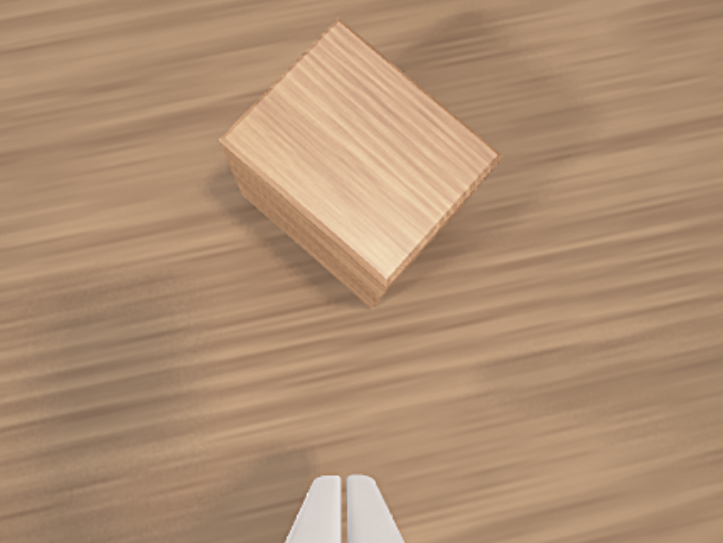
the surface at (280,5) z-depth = 18.2 centimeters
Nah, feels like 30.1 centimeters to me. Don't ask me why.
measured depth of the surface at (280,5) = 18.2 centimeters
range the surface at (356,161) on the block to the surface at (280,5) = 7.6 centimeters
